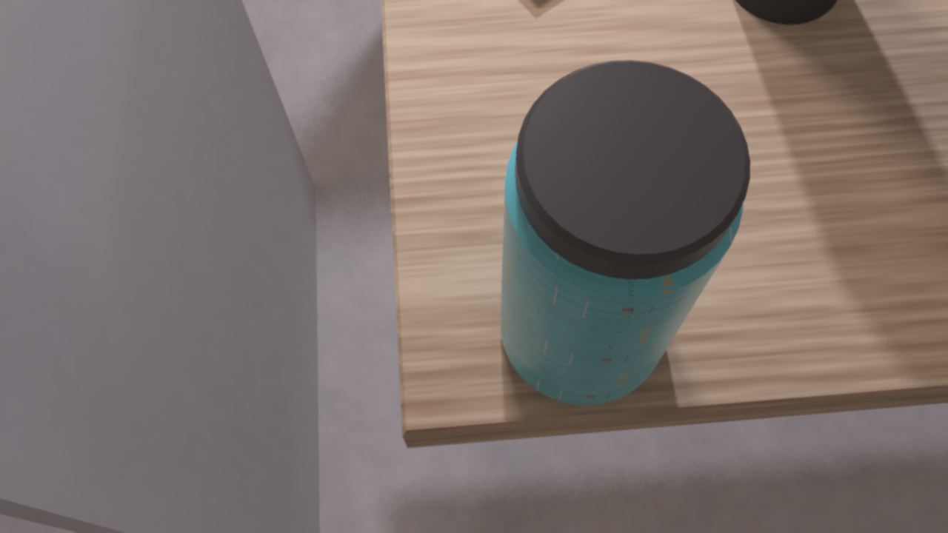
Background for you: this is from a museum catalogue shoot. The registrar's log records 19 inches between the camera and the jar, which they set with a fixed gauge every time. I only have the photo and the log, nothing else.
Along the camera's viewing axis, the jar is 19 inches out.
